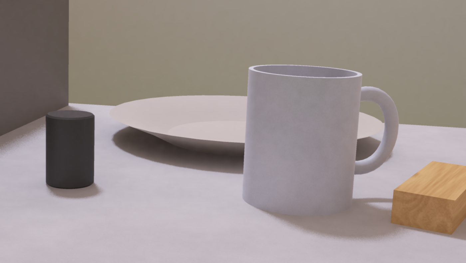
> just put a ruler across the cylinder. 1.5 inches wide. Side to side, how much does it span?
1.5 inches
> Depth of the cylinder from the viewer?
22.4 inches
